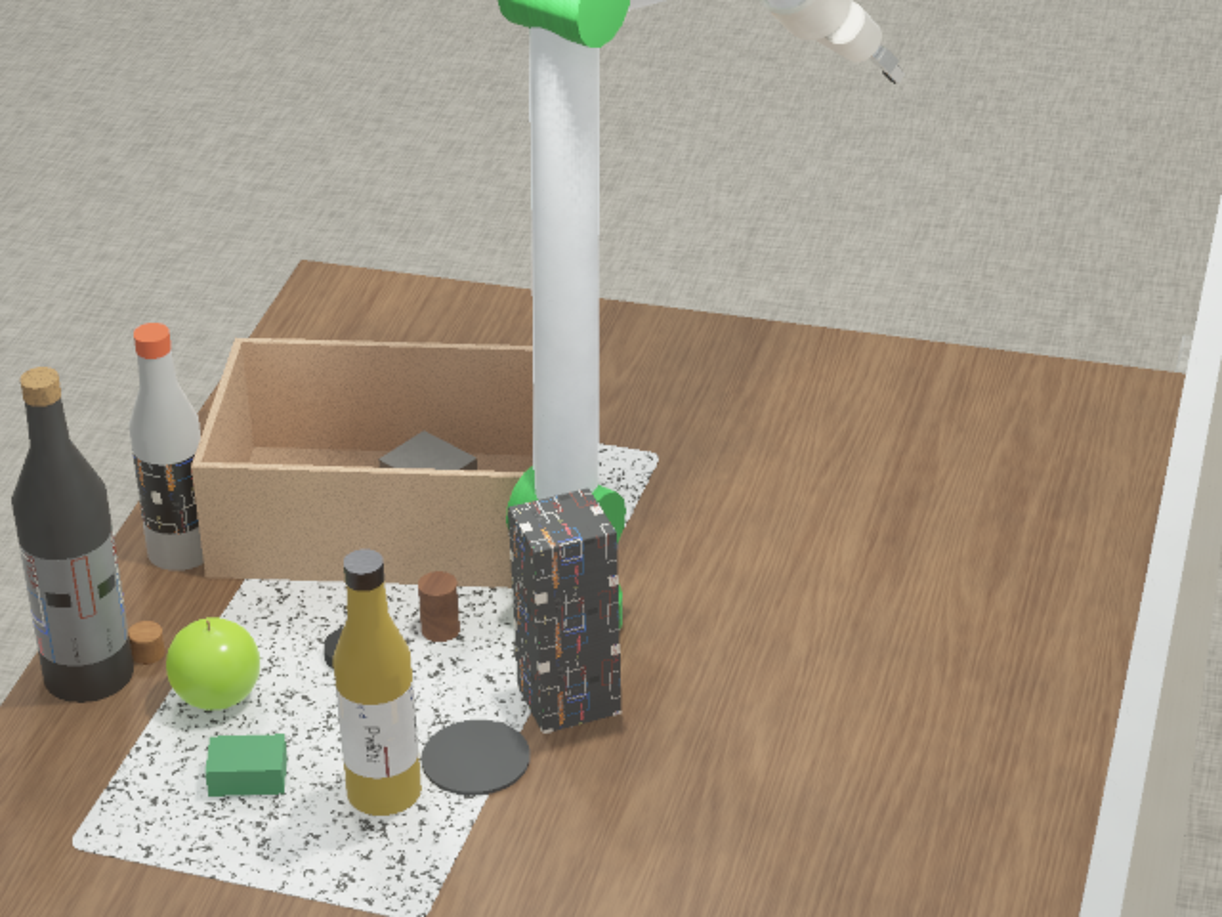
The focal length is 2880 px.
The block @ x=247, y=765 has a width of 0.06 metres.
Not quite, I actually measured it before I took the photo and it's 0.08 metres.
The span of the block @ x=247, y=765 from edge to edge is 0.08 metres.
